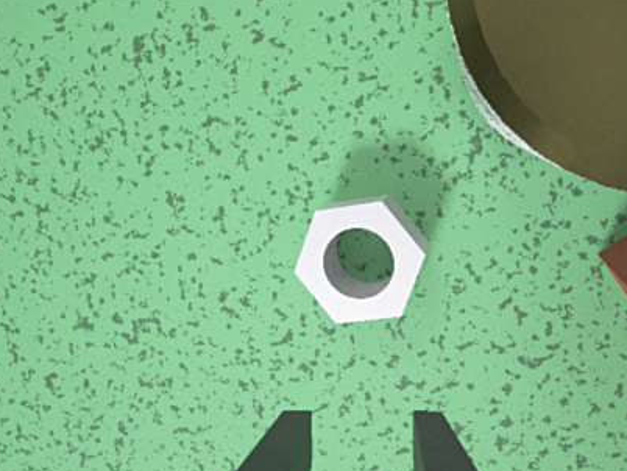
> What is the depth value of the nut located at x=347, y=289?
7.9 inches
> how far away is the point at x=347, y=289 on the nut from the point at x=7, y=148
5.9 inches
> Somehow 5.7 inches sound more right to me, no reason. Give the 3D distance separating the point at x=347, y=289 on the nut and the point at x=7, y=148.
5.9 inches
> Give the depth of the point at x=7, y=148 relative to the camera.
9.6 inches
